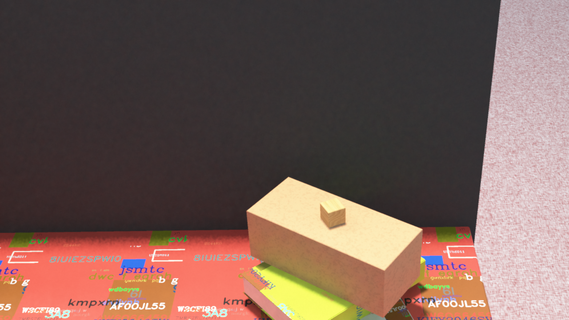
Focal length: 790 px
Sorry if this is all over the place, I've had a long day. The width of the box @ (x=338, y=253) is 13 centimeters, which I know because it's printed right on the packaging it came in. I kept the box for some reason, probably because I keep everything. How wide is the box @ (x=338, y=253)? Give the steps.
Physical size ≈ 13.0 cm (your figure)
There's nothing to calculate: the width is 13.0 cm.
